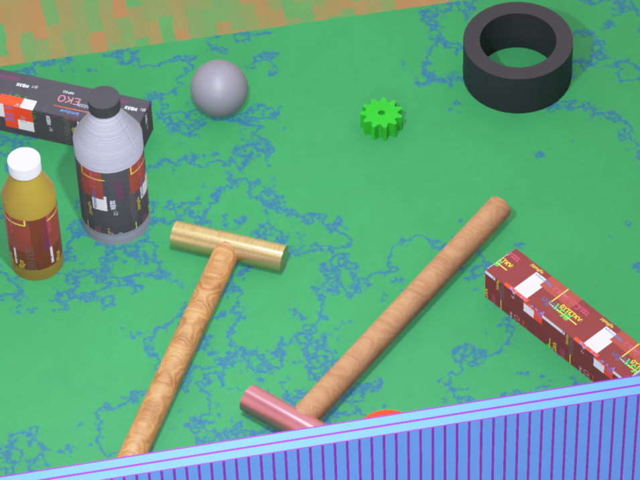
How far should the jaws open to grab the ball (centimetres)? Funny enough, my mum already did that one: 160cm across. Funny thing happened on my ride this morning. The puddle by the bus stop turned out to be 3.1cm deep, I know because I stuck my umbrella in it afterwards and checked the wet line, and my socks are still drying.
That 160cm doesn't fit this picture. I'd estimate 6cm.

